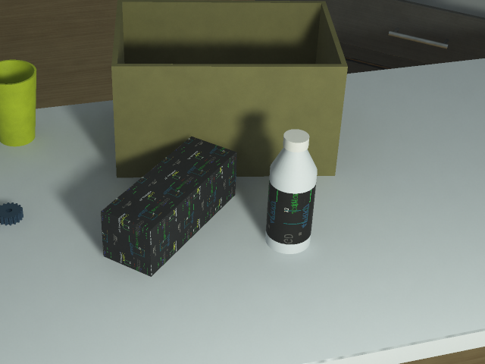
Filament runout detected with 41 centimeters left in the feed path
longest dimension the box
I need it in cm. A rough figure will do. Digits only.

21

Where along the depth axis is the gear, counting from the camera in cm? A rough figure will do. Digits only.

117

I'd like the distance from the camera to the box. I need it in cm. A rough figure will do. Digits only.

110

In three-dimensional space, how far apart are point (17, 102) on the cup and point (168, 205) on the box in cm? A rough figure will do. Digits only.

31

